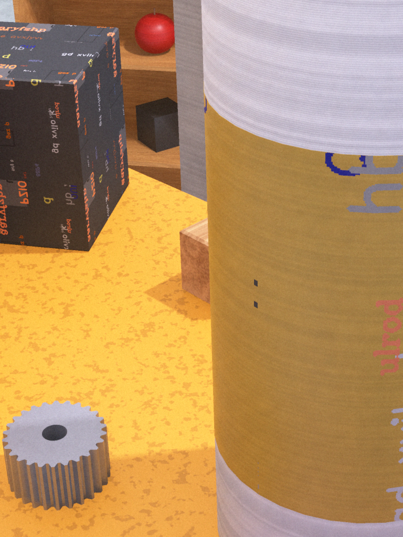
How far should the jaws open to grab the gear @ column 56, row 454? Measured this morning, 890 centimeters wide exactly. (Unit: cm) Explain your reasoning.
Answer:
890 centimeters can't be right, so I'll go by the picture.
Distance ~ 40.7 cm
Edges: (5, 462), (108, 448)
Apparent size = sqrt((108 - 5)**2 + (462 - 448)**2) = 104 px
Focal length ~ 1190 px
Actual size = distance * apparent size / focal length = 40.7 * 104 / 1190 = 3.6 cm
